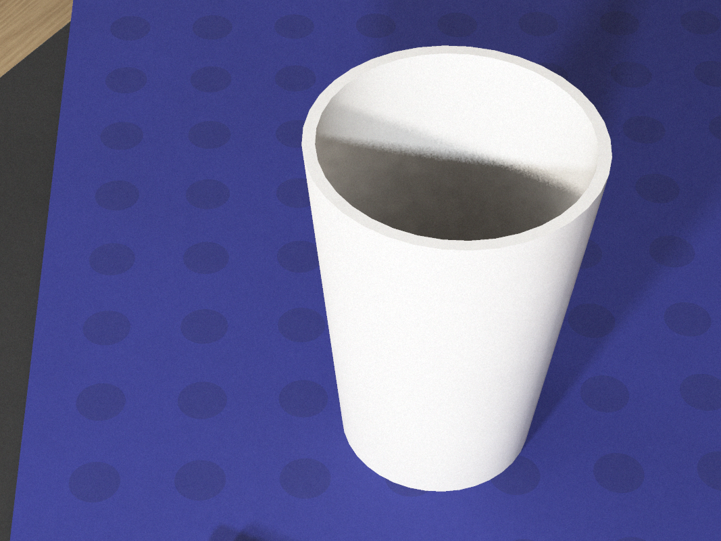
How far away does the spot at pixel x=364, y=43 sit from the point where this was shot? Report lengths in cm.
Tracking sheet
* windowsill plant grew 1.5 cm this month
Approx. 58.9 cm
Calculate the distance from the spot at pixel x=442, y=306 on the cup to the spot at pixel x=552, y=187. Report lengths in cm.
Approx. 5.5 cm
